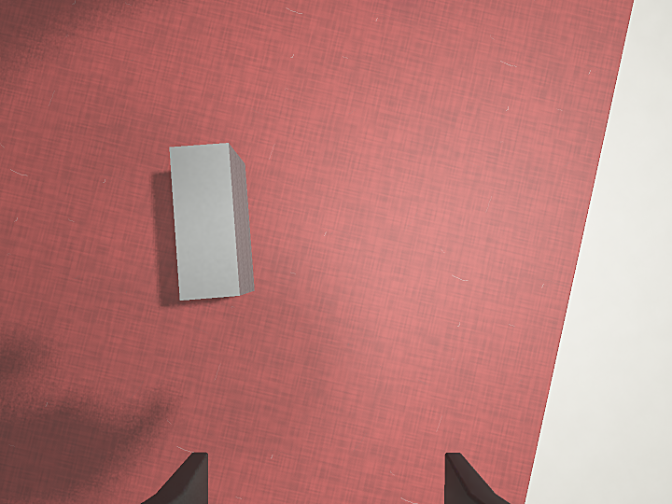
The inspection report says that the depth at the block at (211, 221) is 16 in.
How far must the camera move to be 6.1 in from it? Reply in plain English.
That comes to 9.9 in.

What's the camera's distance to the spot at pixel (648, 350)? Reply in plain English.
The camera is 52.3 in from the spot at pixel (648, 350).

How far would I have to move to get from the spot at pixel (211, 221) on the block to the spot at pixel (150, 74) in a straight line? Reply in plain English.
8.5 in

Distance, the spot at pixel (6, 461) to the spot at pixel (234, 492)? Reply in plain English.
It comes to 9.9 in.

